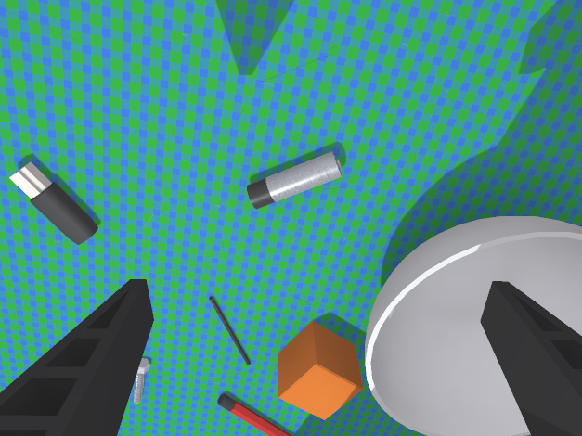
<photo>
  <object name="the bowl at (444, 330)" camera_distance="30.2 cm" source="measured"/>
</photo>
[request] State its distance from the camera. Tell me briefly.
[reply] It's 30.2 cm away.
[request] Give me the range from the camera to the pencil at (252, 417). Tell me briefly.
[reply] That's 34.1 cm.
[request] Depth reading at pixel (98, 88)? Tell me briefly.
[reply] Depth: 22.2 cm.
